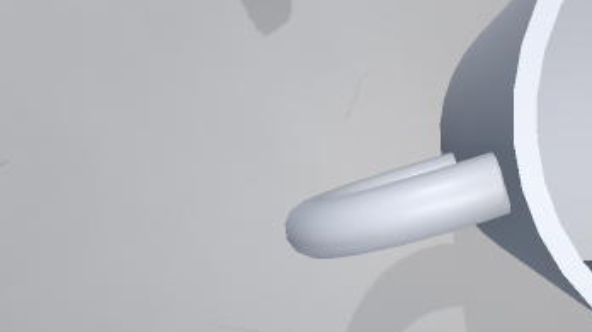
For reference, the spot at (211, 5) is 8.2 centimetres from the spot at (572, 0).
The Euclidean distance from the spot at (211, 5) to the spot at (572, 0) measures 8.2 centimetres.
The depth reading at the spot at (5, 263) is 16.2 centimetres.
